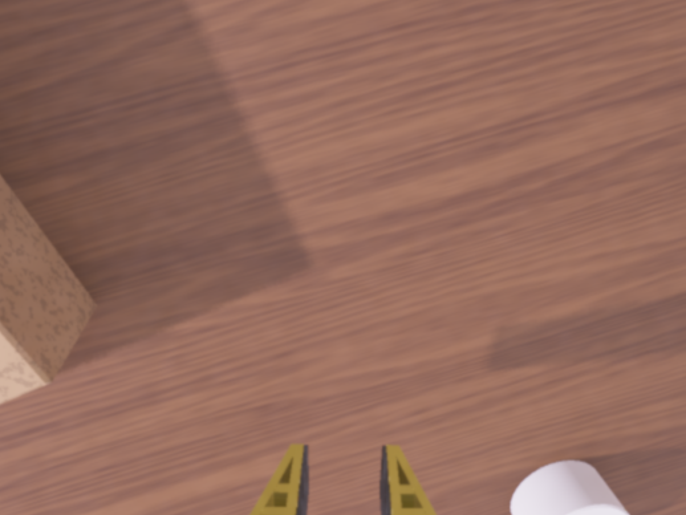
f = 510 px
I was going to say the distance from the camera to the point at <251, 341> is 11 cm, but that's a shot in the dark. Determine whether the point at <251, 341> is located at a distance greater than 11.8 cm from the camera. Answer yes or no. yes
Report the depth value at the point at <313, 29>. roughly 11.9 cm
